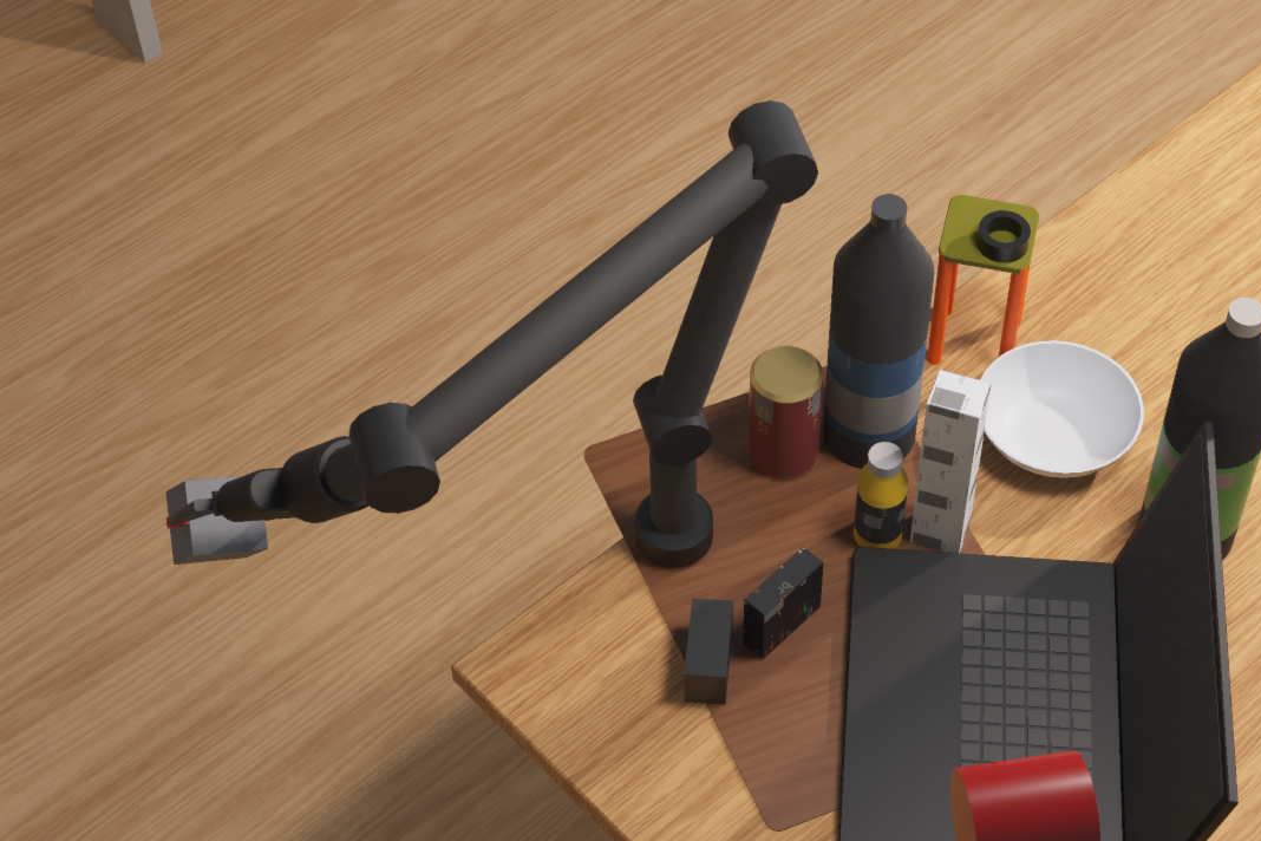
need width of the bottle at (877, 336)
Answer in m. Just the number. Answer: 0.09
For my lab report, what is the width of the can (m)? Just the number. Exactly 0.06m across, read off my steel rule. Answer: 0.06
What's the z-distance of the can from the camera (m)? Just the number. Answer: 1.96
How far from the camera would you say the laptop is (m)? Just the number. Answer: 1.91
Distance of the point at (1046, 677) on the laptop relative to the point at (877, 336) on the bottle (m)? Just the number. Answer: 0.31
